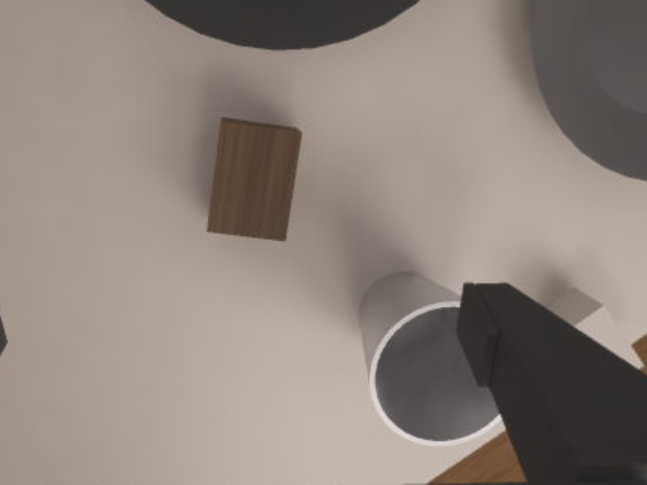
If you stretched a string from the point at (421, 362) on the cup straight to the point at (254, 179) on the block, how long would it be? 0.175 metres
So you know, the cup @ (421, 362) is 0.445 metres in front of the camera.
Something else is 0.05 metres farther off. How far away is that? 0.495 metres
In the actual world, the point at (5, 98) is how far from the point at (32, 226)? 0.084 metres
